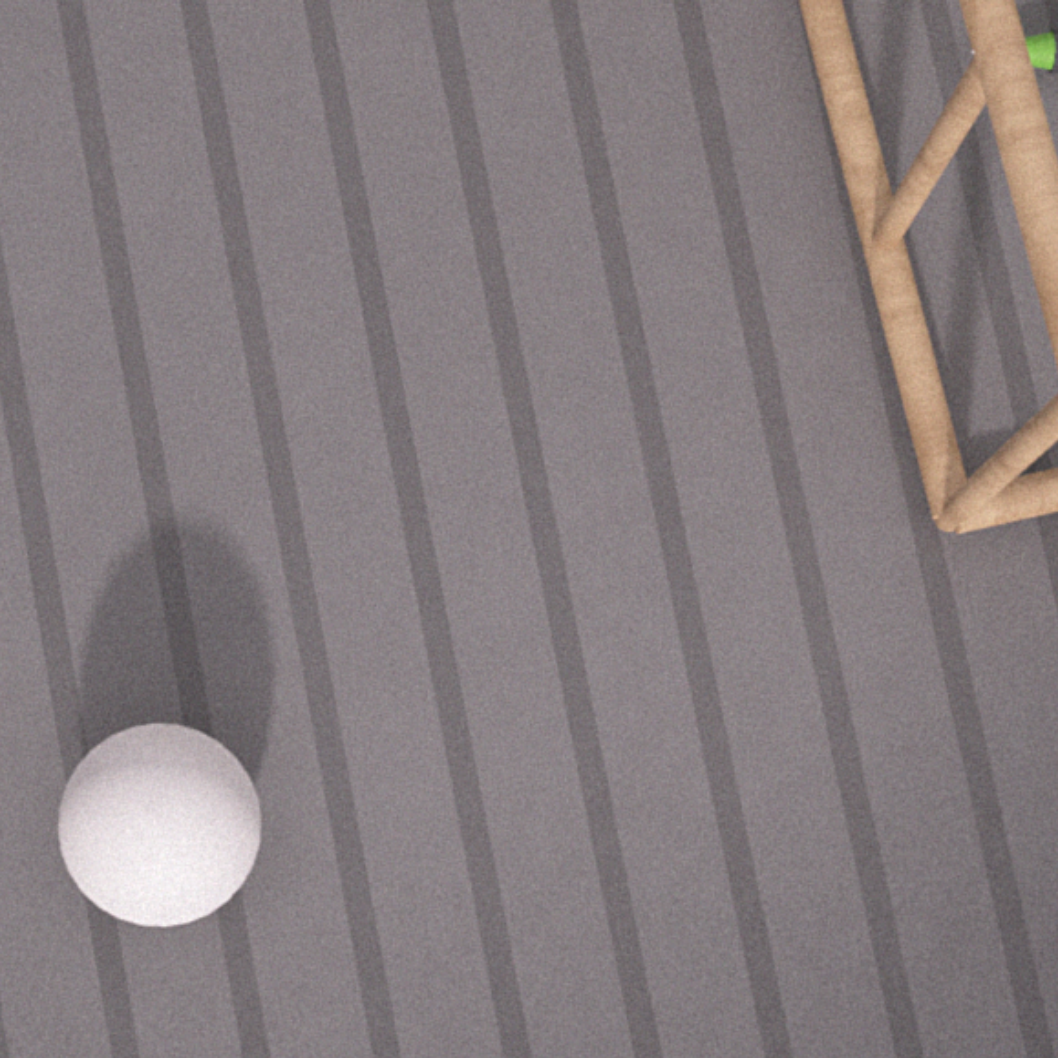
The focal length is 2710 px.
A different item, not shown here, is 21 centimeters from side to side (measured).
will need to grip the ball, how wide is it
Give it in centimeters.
3.4
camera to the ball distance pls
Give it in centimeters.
45.3
